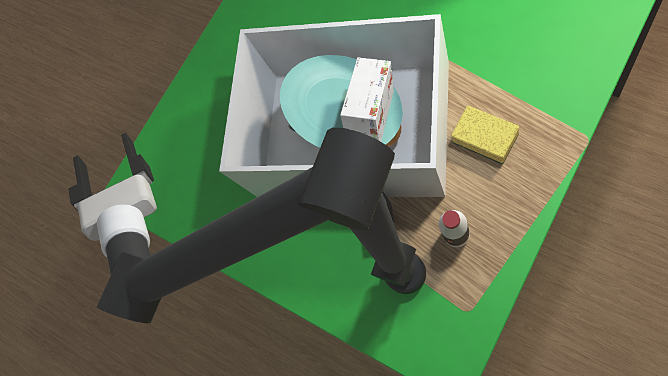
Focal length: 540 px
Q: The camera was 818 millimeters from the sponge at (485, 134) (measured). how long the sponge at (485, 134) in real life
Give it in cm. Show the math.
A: Depth = 81.8 cm, as given
Edge pixels: (458, 122), (512, 146)
Span in the image = √((512 − 458)² + (146 − 122)²) = 59 px
Actual span = depth × span in the image ÷ focal length = 81.8 × 59 ÷ 540 = 8.9 cm
